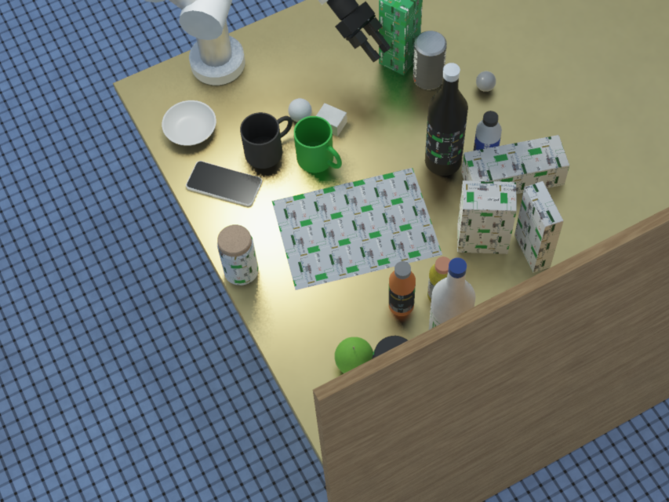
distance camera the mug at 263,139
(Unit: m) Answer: Its depth is about 2.37 m.
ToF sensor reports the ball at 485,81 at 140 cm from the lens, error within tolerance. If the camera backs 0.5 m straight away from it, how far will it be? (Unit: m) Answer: It works out to 1.9 m.
